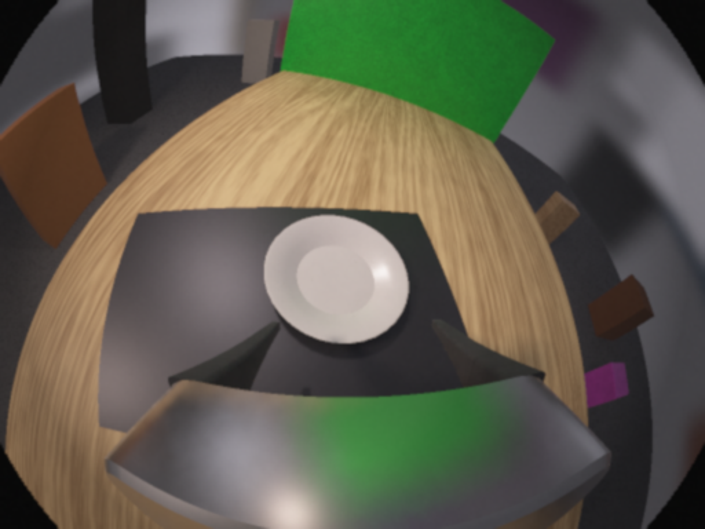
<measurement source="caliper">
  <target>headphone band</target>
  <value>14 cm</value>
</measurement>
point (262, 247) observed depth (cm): 26.7
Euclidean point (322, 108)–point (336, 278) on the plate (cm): 49.6
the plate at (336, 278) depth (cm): 26.5
